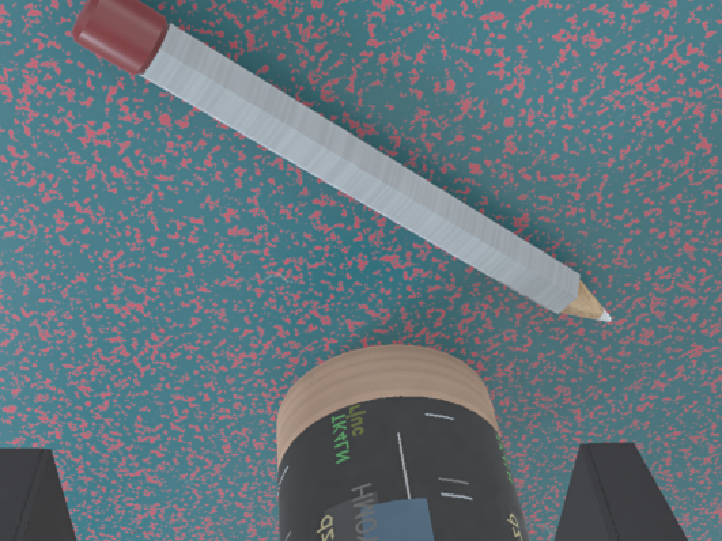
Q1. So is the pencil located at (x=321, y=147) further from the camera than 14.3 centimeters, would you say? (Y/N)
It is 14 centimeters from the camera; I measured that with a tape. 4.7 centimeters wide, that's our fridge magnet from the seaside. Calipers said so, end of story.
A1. N

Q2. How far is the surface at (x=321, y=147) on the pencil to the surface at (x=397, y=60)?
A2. around 1.9 centimeters

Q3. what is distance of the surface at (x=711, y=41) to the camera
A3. around 14.5 centimeters

